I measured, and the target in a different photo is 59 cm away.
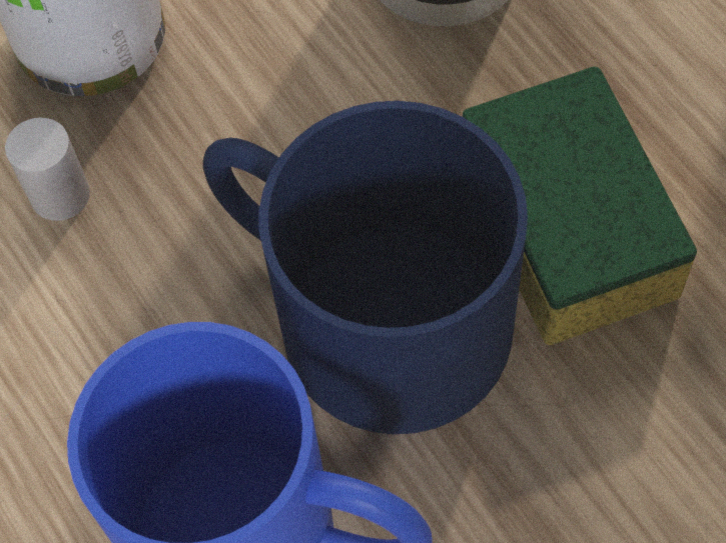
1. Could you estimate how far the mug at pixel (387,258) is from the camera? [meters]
Around 0.548 m
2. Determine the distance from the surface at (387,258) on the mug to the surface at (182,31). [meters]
Around 0.138 m
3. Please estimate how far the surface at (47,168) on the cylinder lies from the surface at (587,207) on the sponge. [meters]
Around 0.196 m
